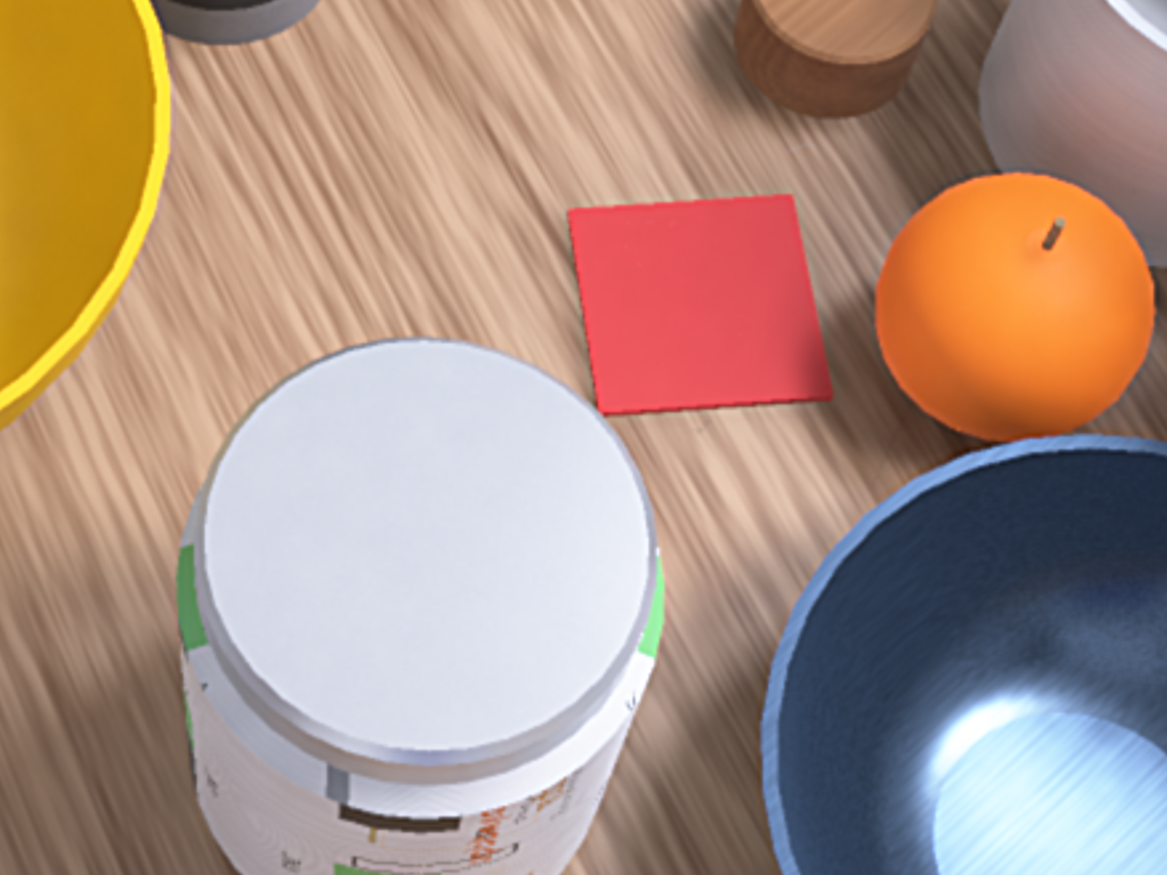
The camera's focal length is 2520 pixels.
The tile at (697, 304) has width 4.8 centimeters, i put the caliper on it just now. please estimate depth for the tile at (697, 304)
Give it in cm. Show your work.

True size = 4.8 cm, as given
Endpoints: (582, 313), (813, 296)
Size in the image = sqrt((813 - 582)**2 + (313 - 296)**2) = 232 px
Distance = focal length * true size / size in the image = 2520 * 4.8 / 232 = 52.1 cm
